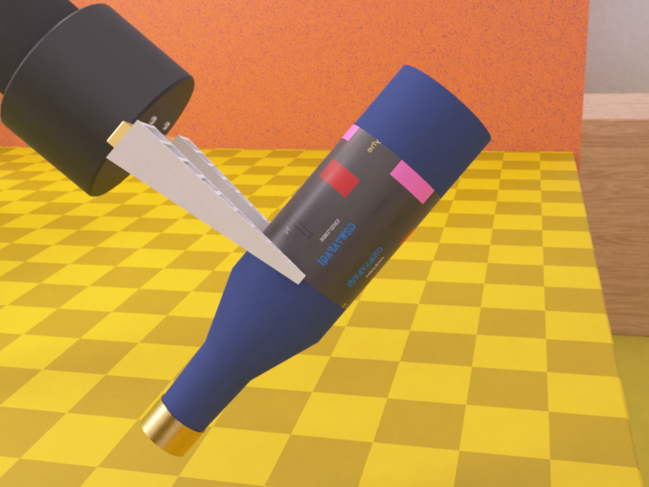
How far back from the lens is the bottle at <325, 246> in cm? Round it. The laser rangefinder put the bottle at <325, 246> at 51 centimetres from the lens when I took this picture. 51 centimetres.
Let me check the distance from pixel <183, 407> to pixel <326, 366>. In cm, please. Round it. Roughly 28 centimetres.
